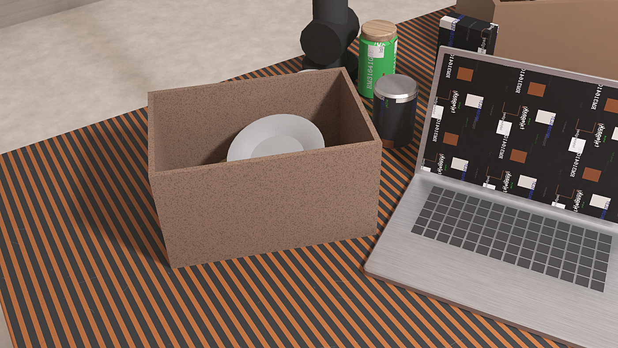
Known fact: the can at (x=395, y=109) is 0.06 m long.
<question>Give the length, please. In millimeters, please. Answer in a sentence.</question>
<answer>Along its longest axis, the can at (x=395, y=109) measures 60 mm.</answer>
